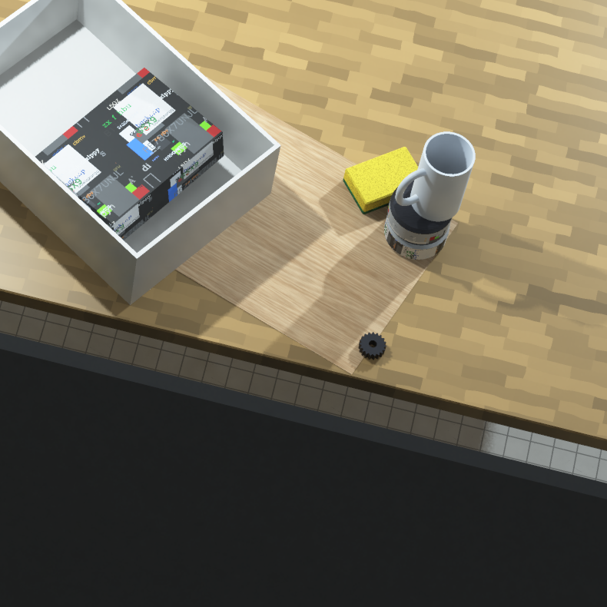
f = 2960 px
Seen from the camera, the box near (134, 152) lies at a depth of 3.87 metres.
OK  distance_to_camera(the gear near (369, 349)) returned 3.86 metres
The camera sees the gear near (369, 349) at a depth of 3.86 metres.
